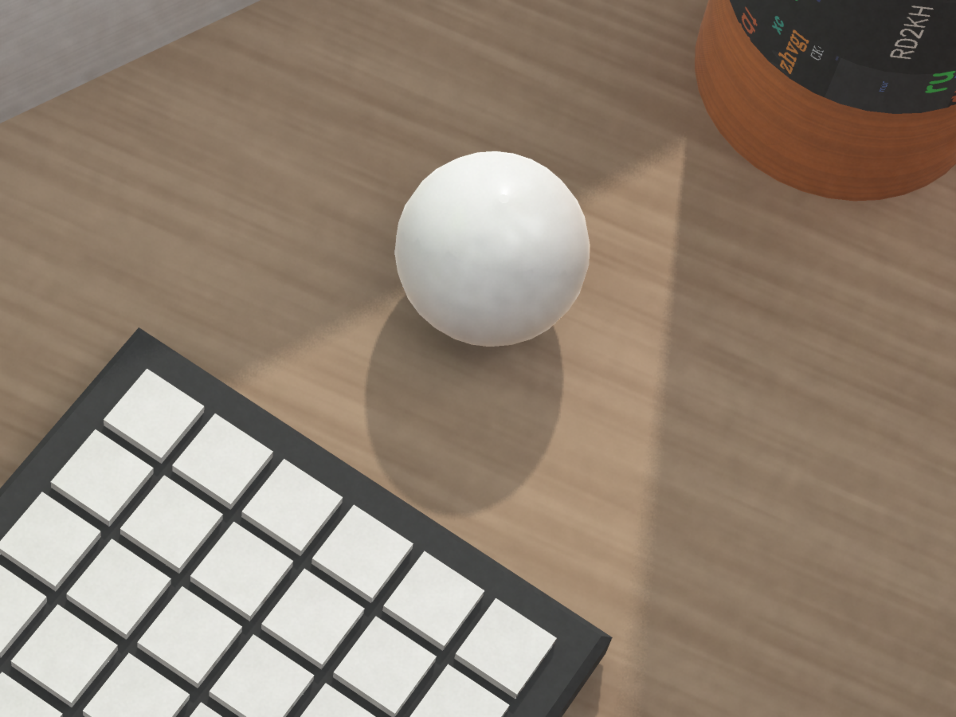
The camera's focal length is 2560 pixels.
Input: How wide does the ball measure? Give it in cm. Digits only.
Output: 4
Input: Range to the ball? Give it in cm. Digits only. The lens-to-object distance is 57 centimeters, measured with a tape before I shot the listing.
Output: 57
